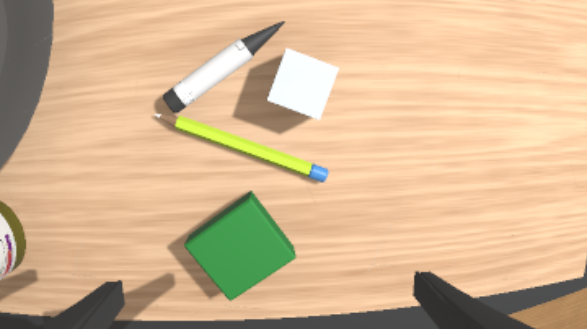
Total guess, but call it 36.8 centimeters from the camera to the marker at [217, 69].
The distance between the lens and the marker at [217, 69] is 24.7 centimeters.
